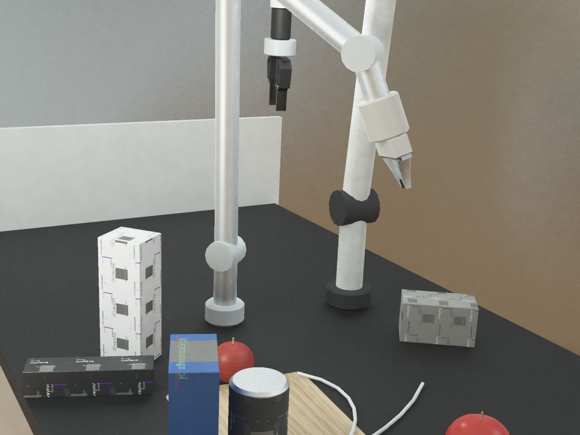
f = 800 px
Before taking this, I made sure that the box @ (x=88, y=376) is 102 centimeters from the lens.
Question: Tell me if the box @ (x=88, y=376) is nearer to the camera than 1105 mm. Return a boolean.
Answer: true

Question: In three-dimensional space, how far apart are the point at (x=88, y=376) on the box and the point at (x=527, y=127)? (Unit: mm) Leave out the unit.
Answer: 2317

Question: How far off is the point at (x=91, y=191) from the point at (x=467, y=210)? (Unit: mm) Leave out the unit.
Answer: 1817

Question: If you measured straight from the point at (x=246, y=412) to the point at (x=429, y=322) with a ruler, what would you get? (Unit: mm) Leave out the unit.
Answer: 450

